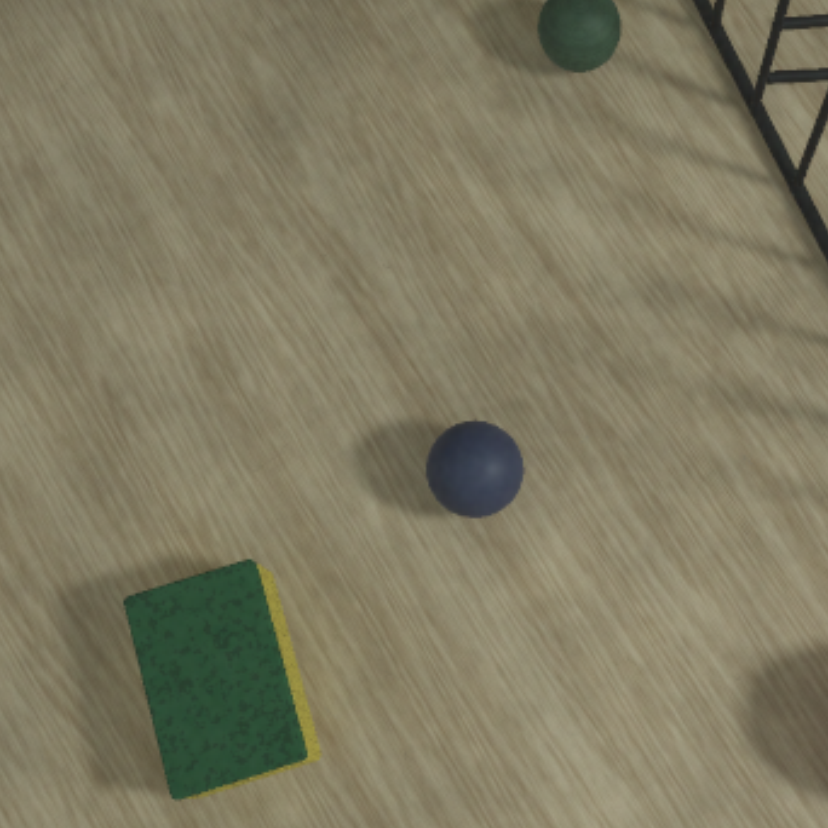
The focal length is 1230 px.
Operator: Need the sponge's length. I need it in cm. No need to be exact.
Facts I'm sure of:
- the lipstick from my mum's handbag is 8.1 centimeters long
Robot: about 9 centimeters
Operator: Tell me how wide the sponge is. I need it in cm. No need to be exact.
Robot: about 6 centimeters
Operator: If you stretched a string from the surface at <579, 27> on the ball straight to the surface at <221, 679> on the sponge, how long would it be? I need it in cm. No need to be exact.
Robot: about 33 centimeters
